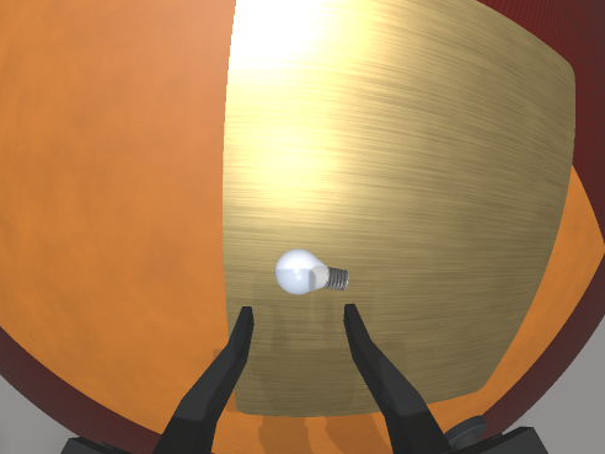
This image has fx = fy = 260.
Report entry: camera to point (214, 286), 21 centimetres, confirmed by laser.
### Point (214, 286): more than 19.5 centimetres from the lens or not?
Yes.

